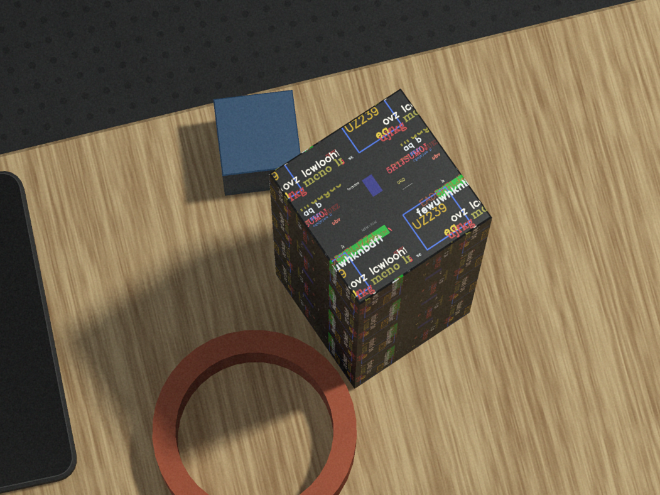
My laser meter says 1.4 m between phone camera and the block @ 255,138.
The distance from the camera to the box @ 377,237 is 1.23 m.
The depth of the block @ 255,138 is 1.4 m.
